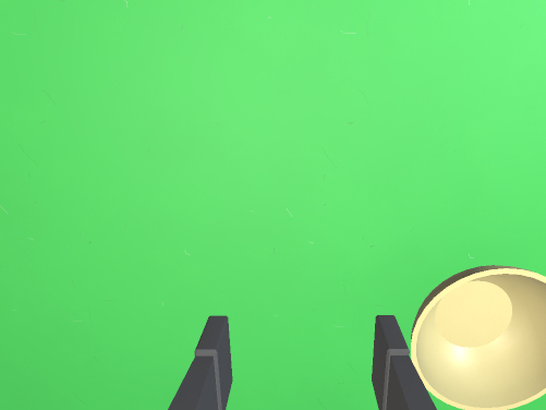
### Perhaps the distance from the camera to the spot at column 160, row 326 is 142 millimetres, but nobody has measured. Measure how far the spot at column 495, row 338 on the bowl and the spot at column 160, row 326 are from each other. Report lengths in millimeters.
215 millimetres

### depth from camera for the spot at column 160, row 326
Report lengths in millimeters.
258 millimetres

